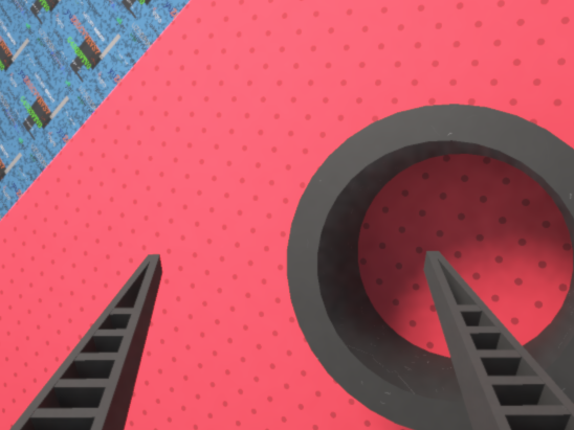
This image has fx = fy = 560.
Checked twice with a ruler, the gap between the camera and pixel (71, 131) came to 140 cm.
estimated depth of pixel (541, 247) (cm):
20
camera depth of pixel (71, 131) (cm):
140
